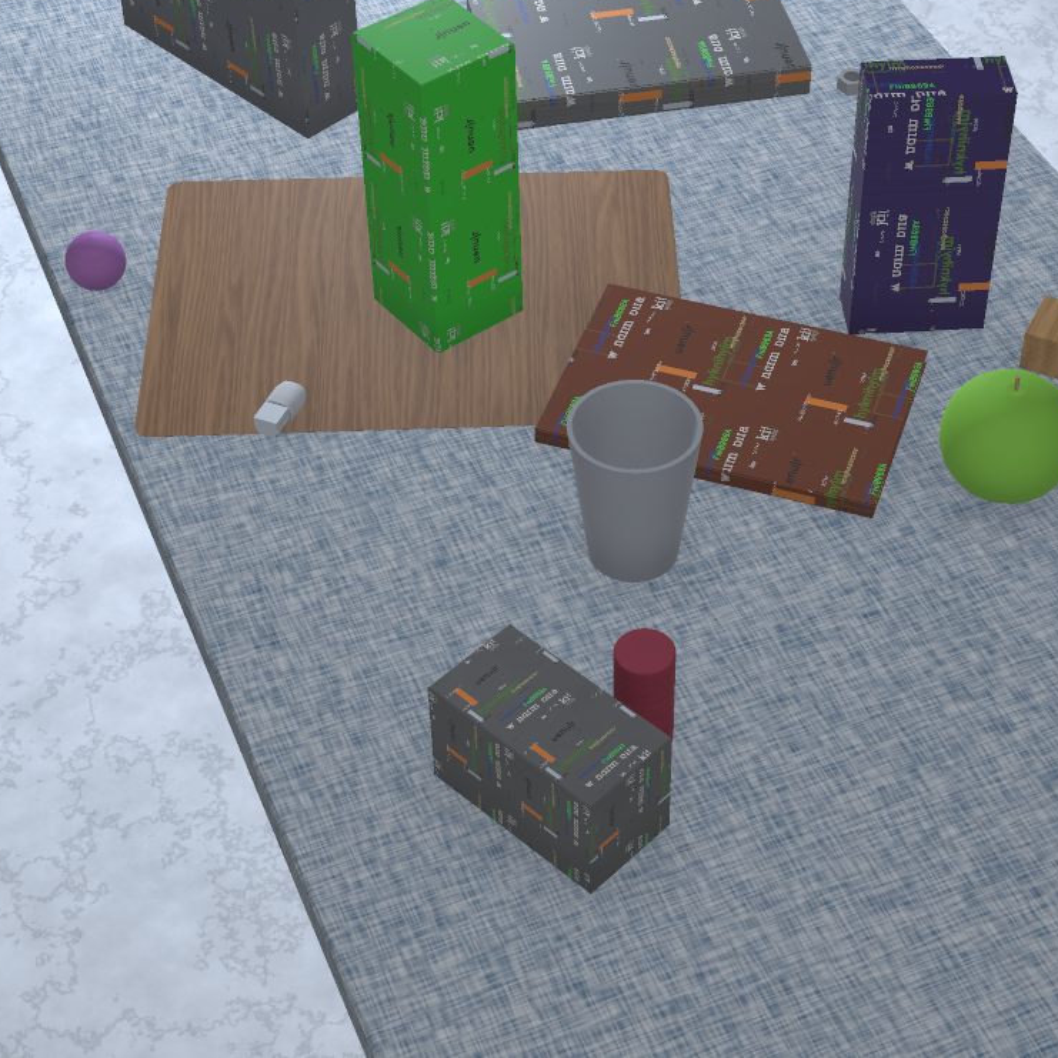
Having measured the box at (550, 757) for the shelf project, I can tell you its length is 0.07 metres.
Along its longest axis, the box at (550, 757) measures 0.07 metres.
